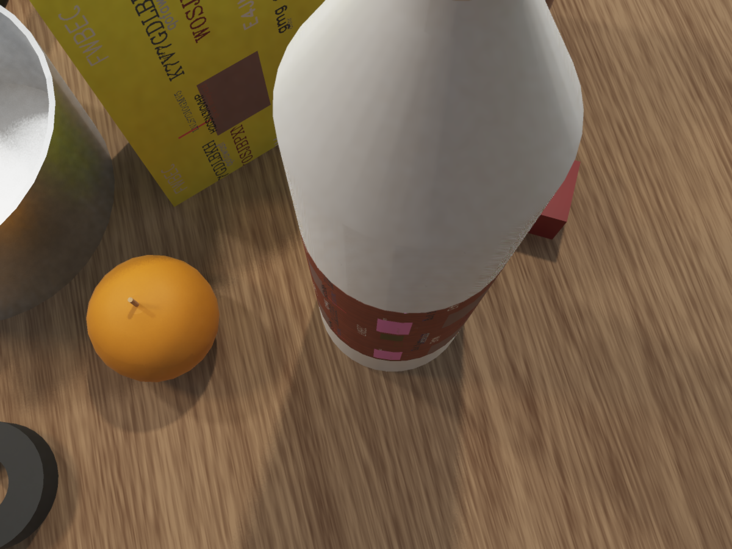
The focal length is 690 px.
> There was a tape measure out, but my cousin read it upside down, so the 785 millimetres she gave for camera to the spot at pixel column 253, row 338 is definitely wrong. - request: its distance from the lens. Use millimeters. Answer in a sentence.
The z-distance from the camera to the spot at pixel column 253, row 338 is 412 millimetres.
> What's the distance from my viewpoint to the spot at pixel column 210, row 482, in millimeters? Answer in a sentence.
The range from the camera to the spot at pixel column 210, row 482 is 389 millimetres.
